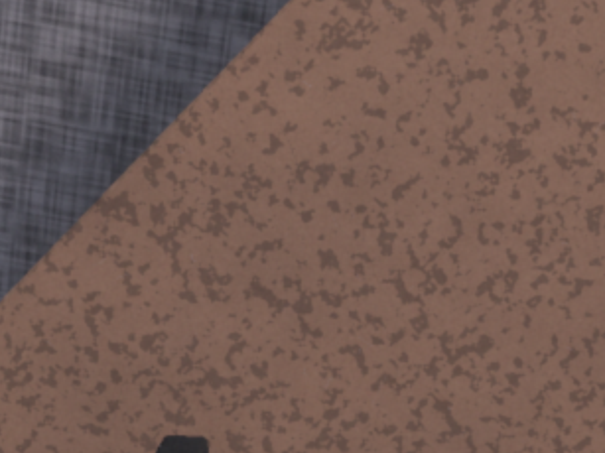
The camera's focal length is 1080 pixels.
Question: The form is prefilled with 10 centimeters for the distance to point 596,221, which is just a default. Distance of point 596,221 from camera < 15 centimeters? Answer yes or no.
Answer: no

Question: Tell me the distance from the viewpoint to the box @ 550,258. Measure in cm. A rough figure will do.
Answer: It's roughly 23 centimeters from the lens.

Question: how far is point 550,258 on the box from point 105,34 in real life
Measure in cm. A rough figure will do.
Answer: Close to 14 centimeters.

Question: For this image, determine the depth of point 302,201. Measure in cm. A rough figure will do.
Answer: It's roughly 24 centimeters from the lens.

